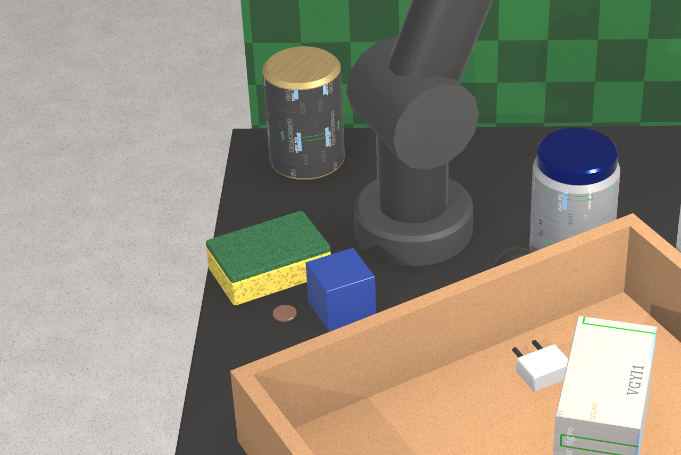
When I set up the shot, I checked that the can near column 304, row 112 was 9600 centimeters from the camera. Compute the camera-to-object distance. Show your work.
9600 centimeters can't be right, so I'll go by the picture.
Real span: about 7.2 cm
Edges: (266, 115), (342, 111)
Apparent span = sqrt((342 - 266)^2 + (115 - 111)^2) = 76 px
Focal length: about 1590 px
Distance from the camera = focal length * real span / apparent span = 1590 * 7.2 / 76 = 150.6 cm
